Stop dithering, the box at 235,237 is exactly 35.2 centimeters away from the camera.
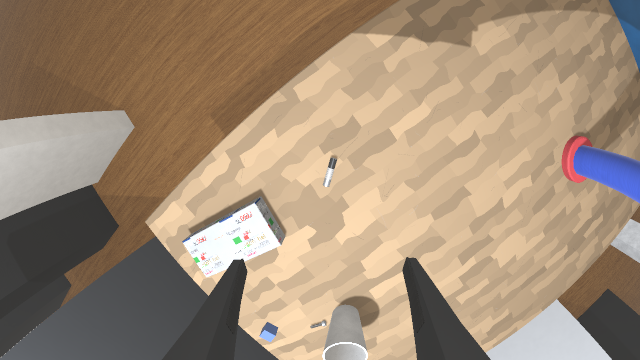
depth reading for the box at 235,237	35.2 centimeters.
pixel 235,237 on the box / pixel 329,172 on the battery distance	15.2 centimeters.
